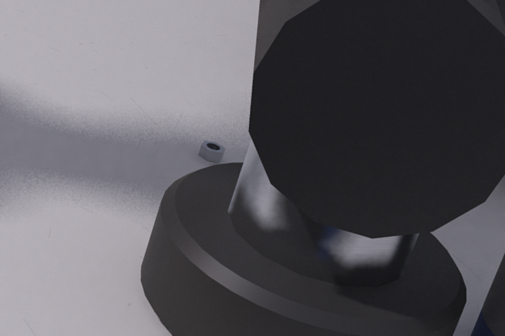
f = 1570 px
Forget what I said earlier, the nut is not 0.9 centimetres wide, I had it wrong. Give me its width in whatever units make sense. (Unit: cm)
I'd estimate 1 centimetre.
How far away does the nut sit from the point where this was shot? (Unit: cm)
Approximately 66.4 centimetres.
